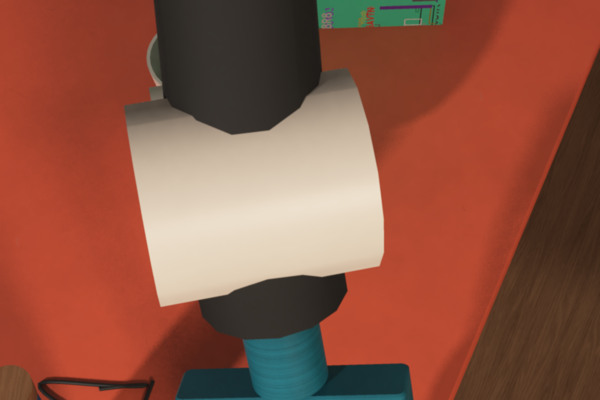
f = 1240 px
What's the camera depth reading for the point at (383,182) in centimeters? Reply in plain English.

Along the camera's viewing axis, the point at (383,182) is 111 centimeters out.

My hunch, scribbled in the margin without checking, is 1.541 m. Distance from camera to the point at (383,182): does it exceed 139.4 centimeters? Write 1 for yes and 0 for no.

0

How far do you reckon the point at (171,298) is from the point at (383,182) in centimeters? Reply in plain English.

Between the point at (171,298) and the point at (383,182), the distance is 50.7 centimeters.

